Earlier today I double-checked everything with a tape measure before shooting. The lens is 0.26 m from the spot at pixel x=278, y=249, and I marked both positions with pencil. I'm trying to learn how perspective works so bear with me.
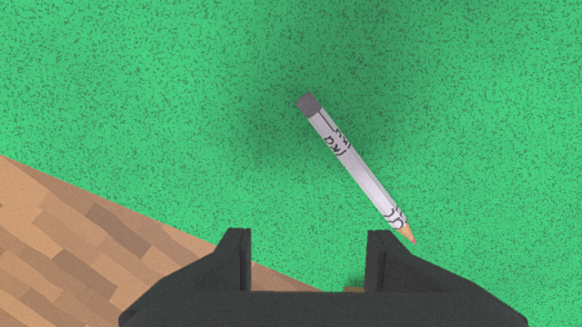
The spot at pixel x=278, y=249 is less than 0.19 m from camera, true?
no
